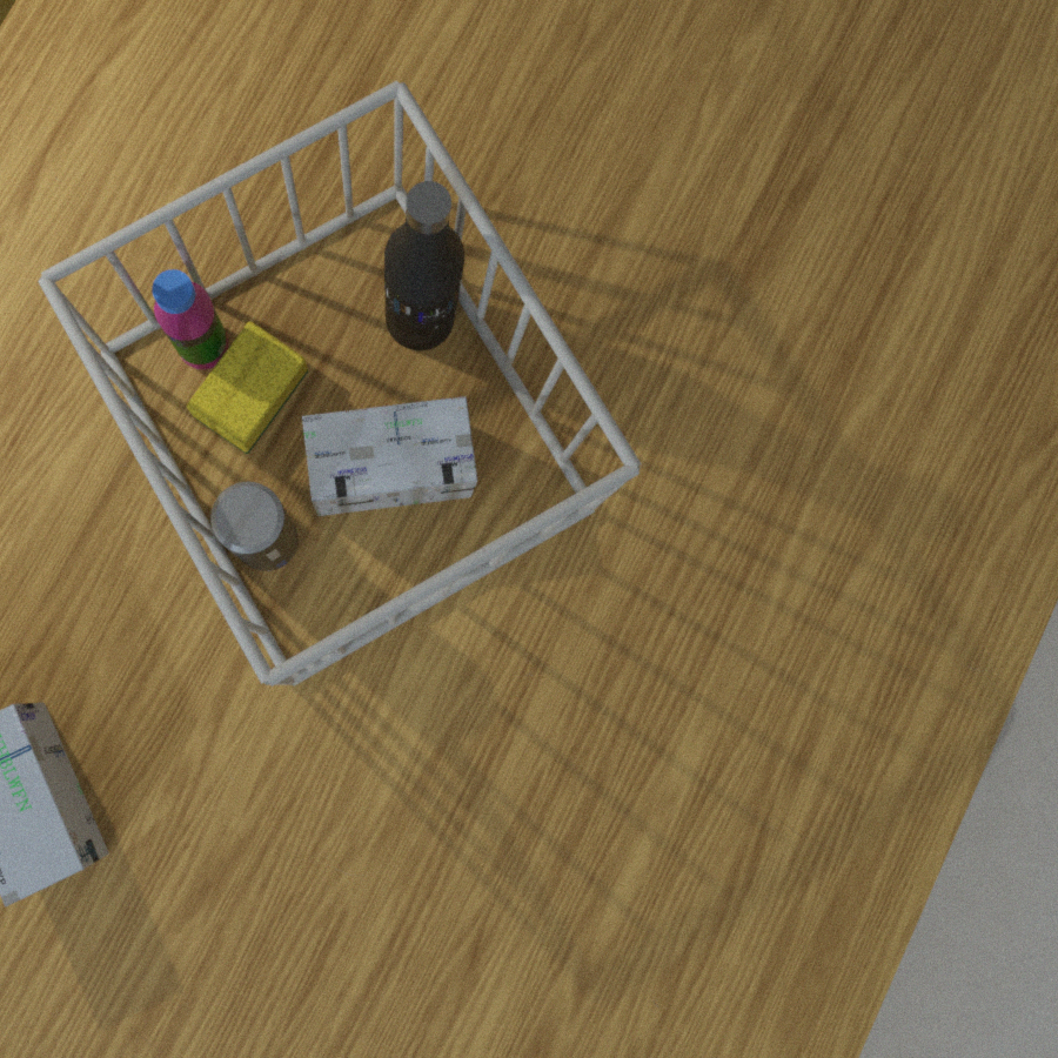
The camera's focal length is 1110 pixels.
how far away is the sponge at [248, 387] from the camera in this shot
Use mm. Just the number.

913

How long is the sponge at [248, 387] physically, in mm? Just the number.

92

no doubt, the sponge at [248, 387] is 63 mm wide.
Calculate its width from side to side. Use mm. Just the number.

63

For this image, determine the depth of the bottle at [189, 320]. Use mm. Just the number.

837

